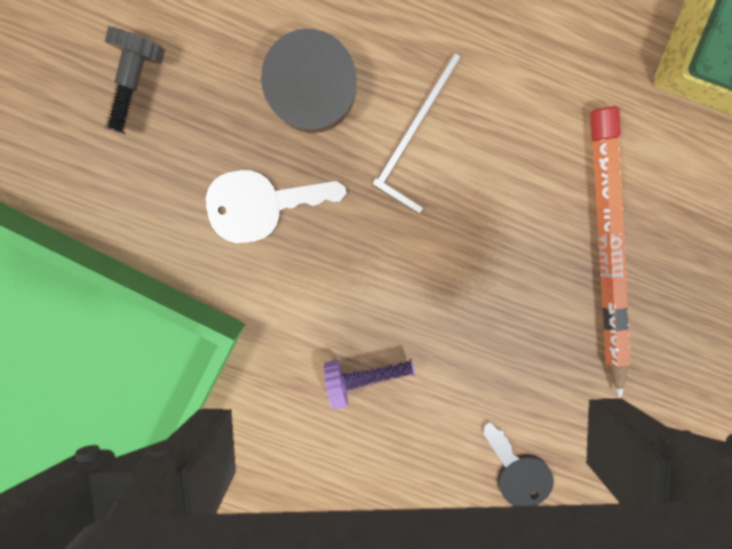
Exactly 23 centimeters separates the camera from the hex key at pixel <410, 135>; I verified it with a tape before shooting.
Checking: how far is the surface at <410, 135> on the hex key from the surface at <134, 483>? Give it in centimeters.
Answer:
17.9 centimeters
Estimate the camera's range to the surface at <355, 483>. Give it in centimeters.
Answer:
26.6 centimeters
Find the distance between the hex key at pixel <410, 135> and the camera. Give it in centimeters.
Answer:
23 centimeters
